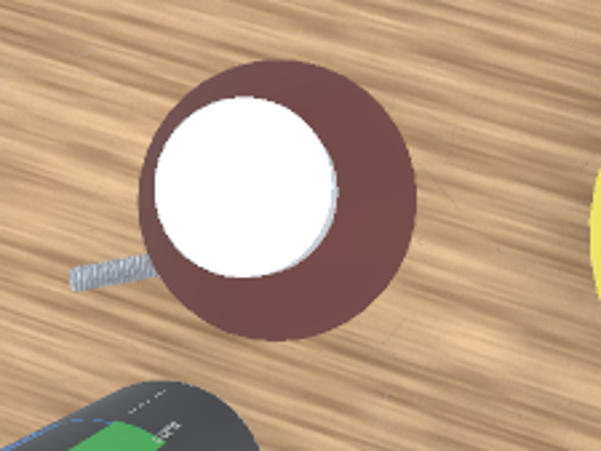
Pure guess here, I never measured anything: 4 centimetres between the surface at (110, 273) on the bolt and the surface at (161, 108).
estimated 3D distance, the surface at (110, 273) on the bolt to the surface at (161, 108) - 6 centimetres
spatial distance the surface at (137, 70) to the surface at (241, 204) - 14 centimetres
